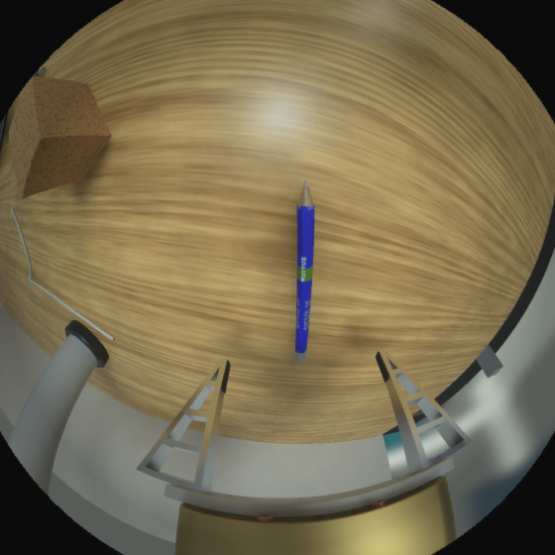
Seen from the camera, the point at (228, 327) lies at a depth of 16.1 cm.
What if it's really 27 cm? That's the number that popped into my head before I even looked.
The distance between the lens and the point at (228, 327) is 16.1 cm.
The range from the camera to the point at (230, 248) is 12.5 cm.
